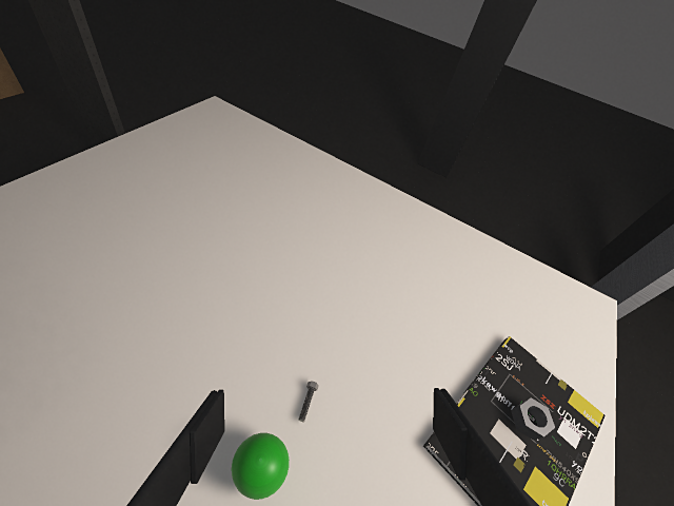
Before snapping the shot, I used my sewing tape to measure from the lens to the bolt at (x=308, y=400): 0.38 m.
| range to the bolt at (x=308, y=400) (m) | 0.38 |
